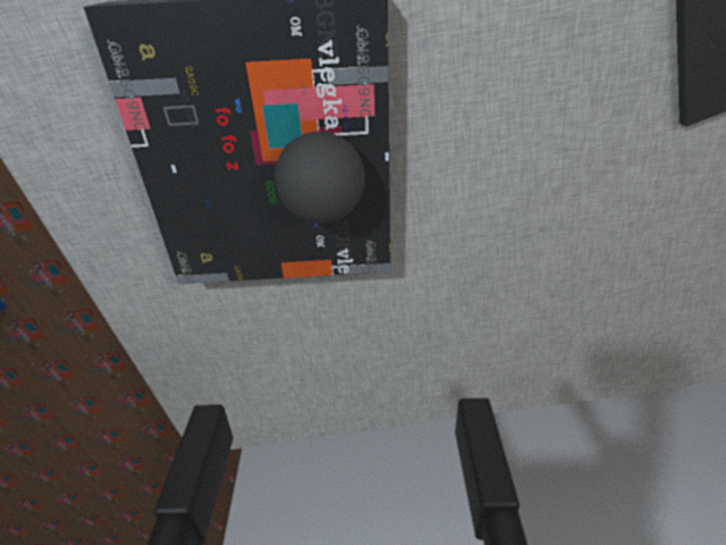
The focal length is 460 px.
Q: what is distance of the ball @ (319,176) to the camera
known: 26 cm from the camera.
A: 26 cm
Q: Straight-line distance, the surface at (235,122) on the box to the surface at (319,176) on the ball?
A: 7.8 cm
